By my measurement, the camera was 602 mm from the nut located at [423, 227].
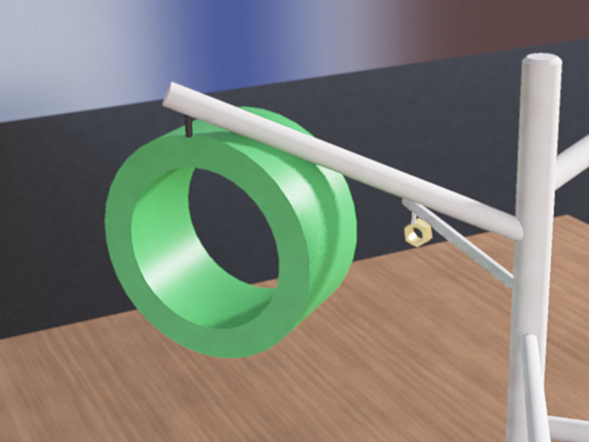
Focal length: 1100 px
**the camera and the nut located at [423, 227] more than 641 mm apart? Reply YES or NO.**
NO

